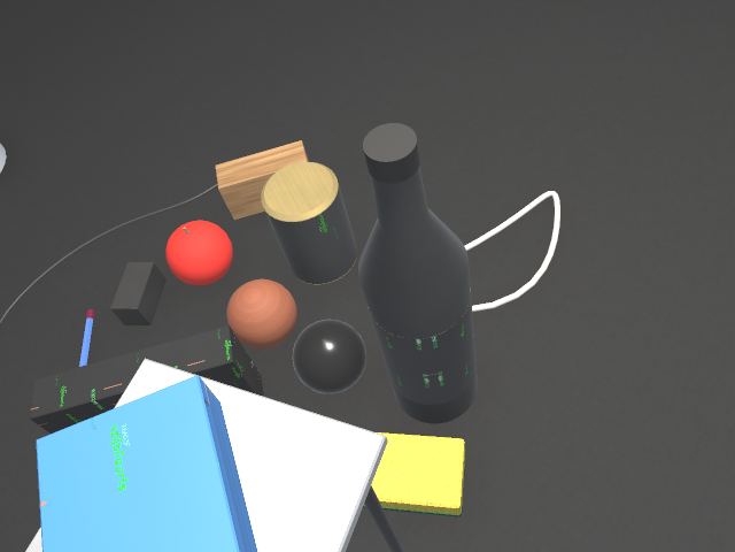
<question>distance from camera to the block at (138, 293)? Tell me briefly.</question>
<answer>69 cm.</answer>
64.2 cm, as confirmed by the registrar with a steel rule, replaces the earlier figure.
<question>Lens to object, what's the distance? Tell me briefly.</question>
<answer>The stated value is 64.2 cm.</answer>
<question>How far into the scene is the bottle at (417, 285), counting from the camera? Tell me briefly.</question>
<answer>Depth: 40.2 cm.</answer>
